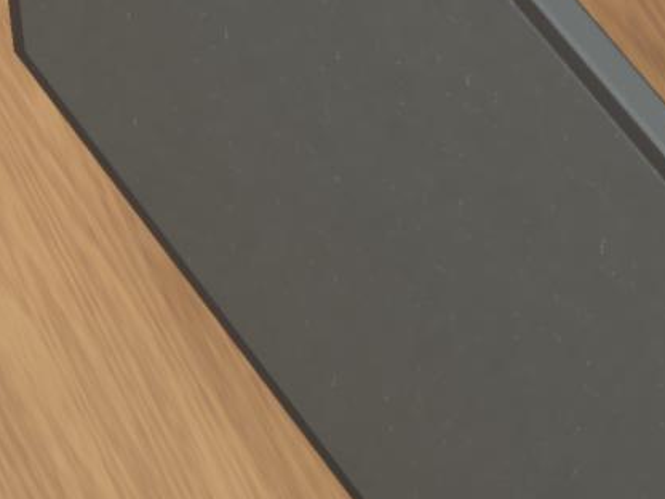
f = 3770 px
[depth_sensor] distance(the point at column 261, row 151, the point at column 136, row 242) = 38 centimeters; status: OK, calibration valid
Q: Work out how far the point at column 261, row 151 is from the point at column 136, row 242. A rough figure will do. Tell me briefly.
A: That's given as 38 centimeters.
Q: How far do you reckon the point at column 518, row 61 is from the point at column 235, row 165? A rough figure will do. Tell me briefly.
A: 29 centimeters
